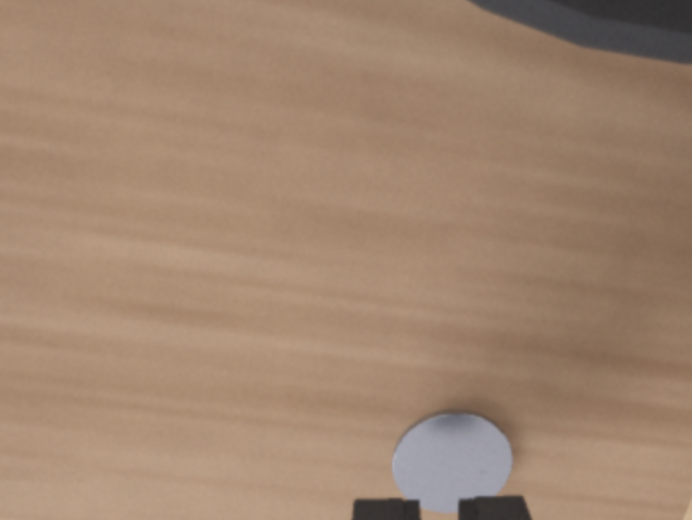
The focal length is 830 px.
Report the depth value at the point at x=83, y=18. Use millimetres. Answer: 124 mm.
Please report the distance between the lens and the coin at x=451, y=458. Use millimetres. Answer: 154 mm.
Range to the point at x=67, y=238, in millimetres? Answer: 137 mm.
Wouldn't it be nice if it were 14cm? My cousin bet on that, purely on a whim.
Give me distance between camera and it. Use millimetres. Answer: 137 mm.
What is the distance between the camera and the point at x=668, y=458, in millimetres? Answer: 158 mm.
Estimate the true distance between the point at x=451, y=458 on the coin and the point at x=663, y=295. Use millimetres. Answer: 48 mm.
